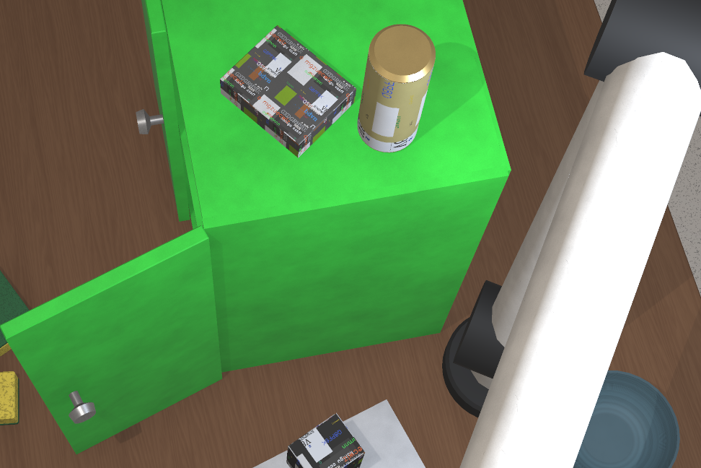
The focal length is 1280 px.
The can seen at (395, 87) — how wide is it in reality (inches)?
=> 2 inches
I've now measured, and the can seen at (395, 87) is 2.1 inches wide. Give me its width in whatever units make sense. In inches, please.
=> 2.1 inches
